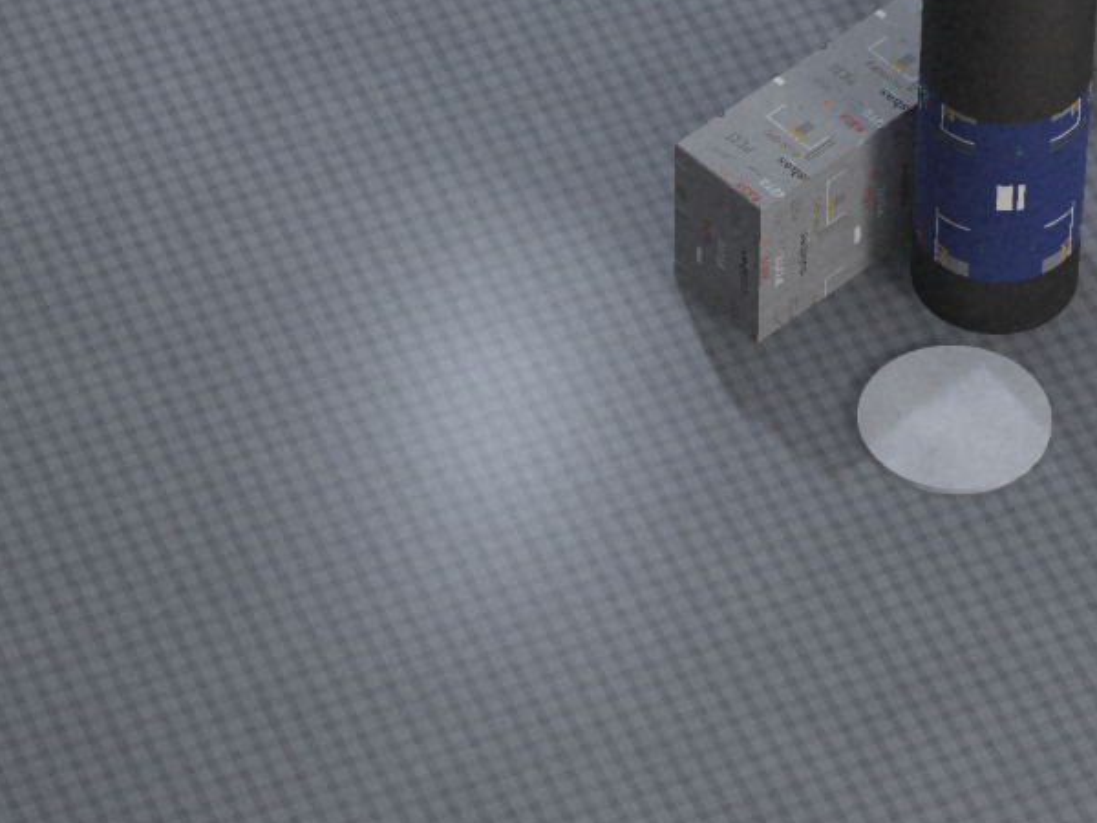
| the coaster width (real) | 10 cm. |
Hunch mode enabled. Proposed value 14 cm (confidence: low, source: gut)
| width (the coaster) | 10 cm. |
